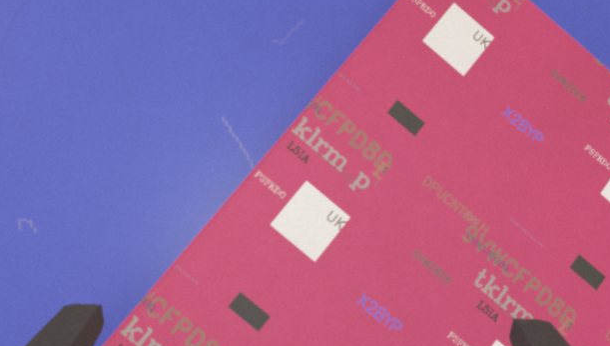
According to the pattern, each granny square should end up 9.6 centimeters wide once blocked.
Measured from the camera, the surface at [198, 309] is 13.3 centimeters away.
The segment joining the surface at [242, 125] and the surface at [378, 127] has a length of 4 centimeters.
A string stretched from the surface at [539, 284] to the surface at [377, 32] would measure 8.3 centimeters.
